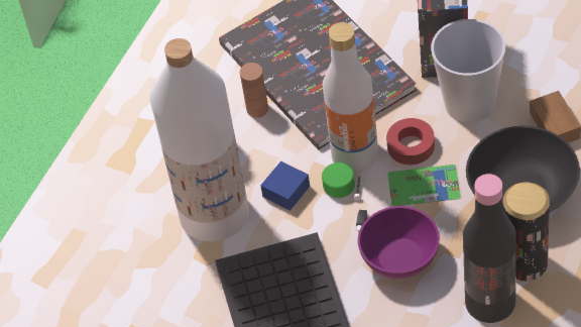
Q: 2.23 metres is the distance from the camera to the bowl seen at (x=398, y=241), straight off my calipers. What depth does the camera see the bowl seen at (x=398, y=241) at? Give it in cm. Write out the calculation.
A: Depth ~ 223.0 cm (as stated)
Answer: 223.0 cm
